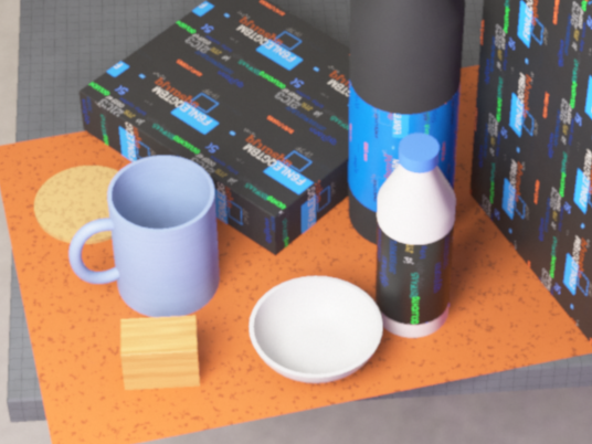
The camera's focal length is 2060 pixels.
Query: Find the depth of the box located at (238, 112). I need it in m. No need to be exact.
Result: 1.8 metres
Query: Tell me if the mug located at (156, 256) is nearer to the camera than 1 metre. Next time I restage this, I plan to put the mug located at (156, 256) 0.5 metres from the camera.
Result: No
